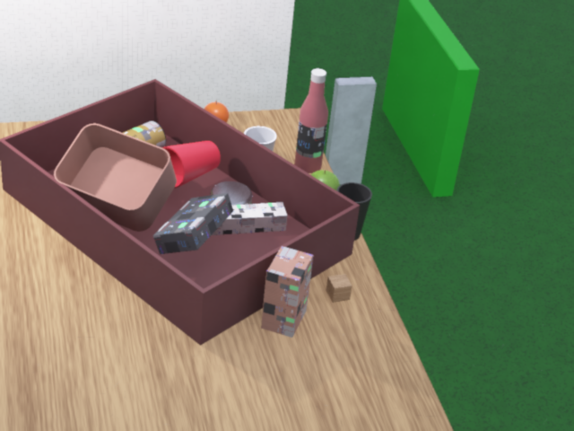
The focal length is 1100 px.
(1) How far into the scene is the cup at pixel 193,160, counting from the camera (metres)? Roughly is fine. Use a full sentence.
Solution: The camera is separated from the cup at pixel 193,160 by 2.2 metres.
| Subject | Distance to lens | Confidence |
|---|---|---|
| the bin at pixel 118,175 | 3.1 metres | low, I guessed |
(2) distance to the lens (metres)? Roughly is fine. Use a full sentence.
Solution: The distance from the camera to the bin at pixel 118,175 is 2.2 metres.
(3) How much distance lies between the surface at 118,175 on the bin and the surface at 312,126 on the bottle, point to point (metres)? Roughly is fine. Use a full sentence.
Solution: The vector from the surface at 118,175 on the bin to the surface at 312,126 on the bottle has a length of 0.4 metres.
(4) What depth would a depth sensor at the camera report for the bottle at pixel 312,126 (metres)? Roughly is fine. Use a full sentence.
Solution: The range from the camera to the bottle at pixel 312,126 is 2.3 metres.
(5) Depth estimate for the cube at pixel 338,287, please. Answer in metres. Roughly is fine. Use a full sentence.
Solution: The camera depth at the cube at pixel 338,287 is 2 metres.
